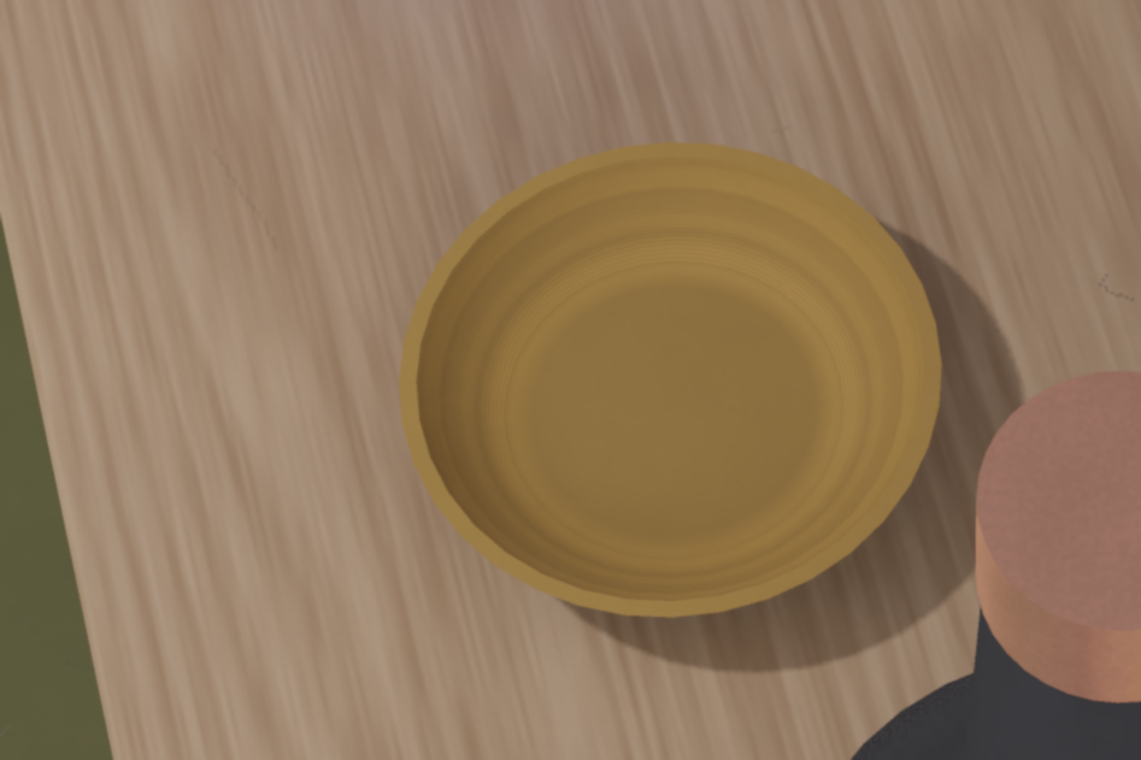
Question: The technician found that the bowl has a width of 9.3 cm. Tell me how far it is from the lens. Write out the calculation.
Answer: Physical size: about 9.3 cm (given)
Edge pixels: (401, 410), (939, 348)
Apparent size = sqrt((939 - 401)^2 + (410 - 348)^2) = 542 px
Focal length: about 4810 px
Depth = focal length * physical size / apparent size = 4810 * 9.3 / 542 = 82.5 cm
